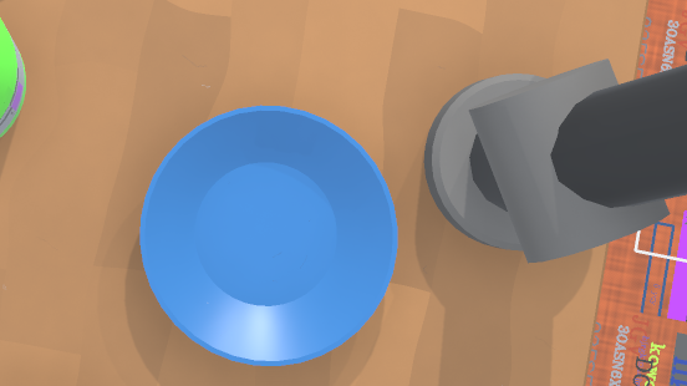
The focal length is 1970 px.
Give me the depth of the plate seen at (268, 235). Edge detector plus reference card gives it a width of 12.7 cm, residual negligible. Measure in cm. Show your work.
Real span ≈ 12.7 cm (as stated)
Endpoints: (141, 235), (396, 235)
Span in the image = 396 - 141 = 255 px
Depth = focal length * real span / span in the image = 1970 * 12.7 / 255 = 98.1 cm
